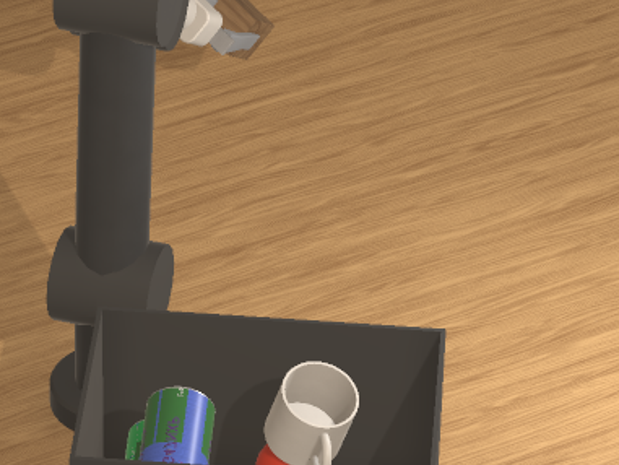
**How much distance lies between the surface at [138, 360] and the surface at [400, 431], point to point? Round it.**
About 1 foot

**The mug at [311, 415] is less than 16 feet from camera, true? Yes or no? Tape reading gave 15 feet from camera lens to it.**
Yes

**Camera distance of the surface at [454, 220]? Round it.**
About 17 feet

